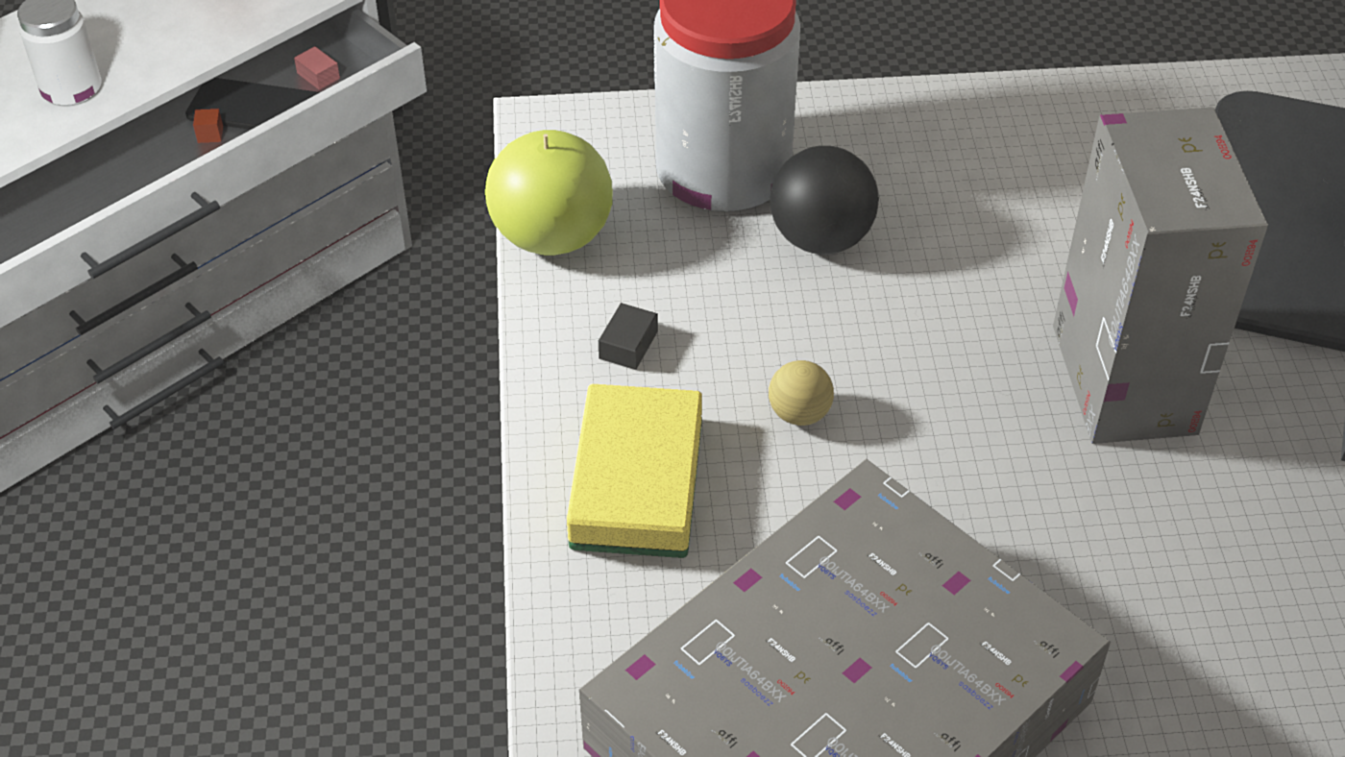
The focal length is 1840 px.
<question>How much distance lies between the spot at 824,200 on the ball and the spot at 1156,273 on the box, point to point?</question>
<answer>Roughly 22.7cm.</answer>
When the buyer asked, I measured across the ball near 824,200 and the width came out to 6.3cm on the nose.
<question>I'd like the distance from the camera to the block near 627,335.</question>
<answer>104.4cm from the camera.</answer>
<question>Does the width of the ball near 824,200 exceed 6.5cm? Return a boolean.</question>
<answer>false</answer>
